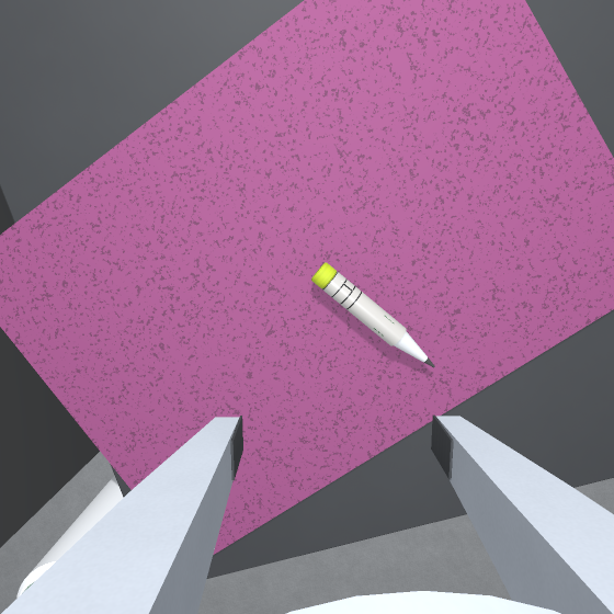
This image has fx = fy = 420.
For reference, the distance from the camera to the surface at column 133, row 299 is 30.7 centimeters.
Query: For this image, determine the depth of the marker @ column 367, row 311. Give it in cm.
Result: The camera is separated from the marker @ column 367, row 311 by 28.7 centimeters.
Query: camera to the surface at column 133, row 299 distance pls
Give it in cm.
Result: In camera coordinates, the surface at column 133, row 299 has a depth of 30.7 centimeters.
